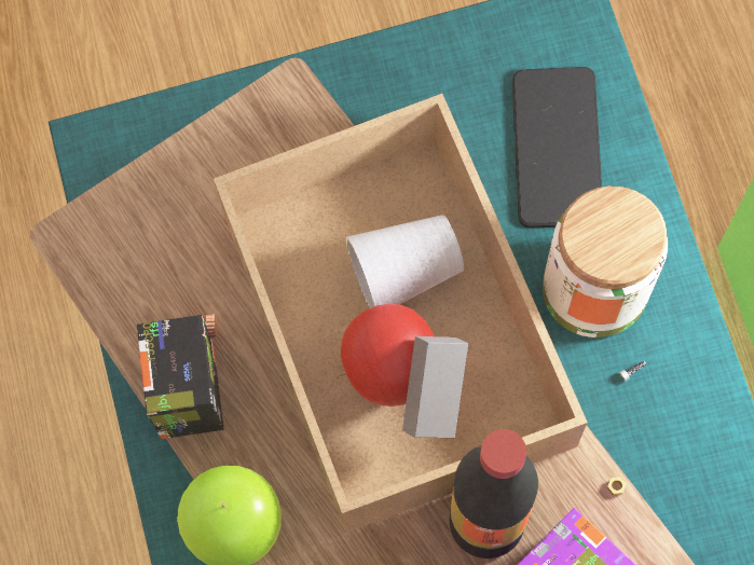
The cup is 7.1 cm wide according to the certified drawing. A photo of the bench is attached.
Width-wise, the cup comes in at 7.1 cm.
